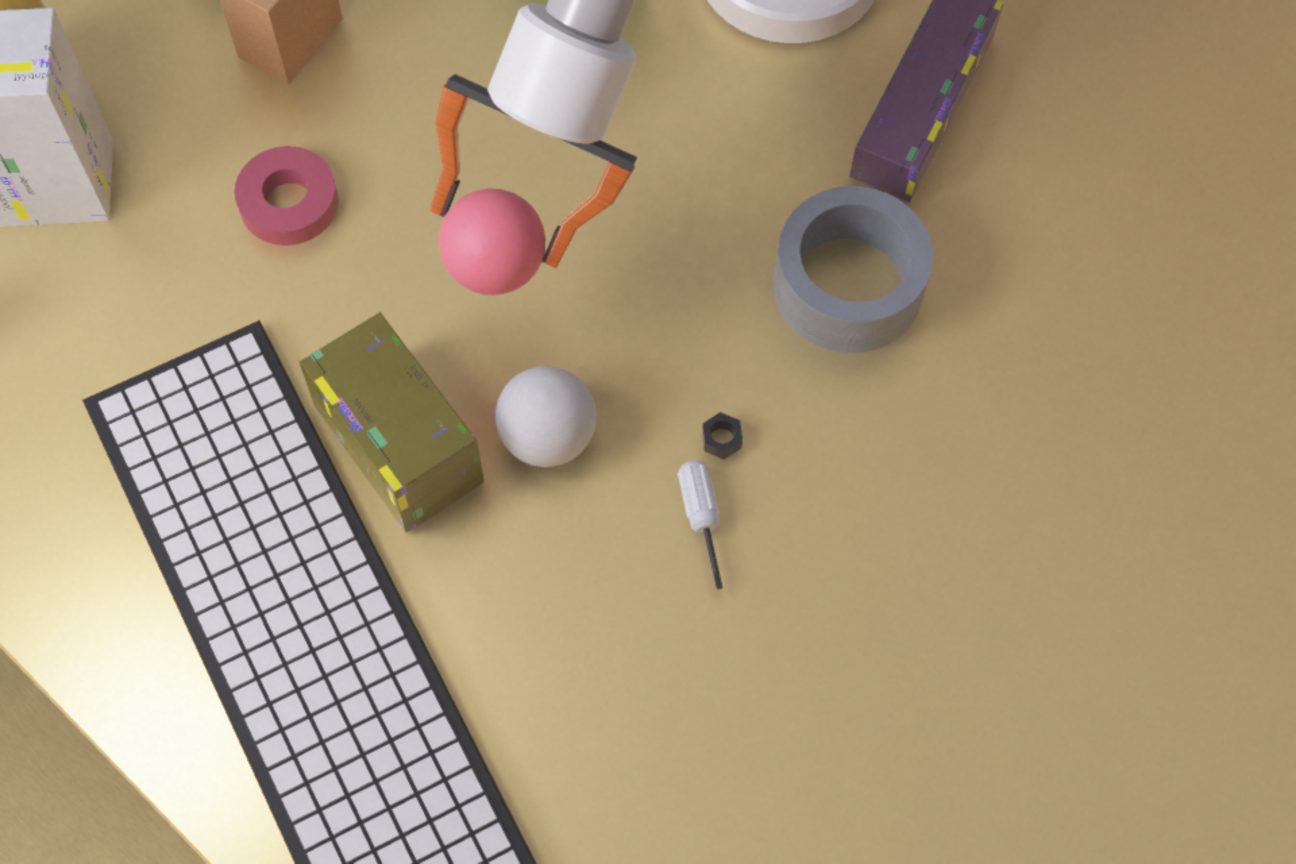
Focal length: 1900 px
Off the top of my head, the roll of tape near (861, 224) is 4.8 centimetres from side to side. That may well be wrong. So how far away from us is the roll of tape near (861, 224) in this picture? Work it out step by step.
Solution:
Real size ≈ 10.2 cm
Endpoints: (777, 254), (926, 284)
Size in pixels = sqrt((926 - 777)^2 + (284 - 254)^2) = 152 px
Distance = focal length * real size / size in pixels = 1900 * 10.2 / 152 = 127.5 cm
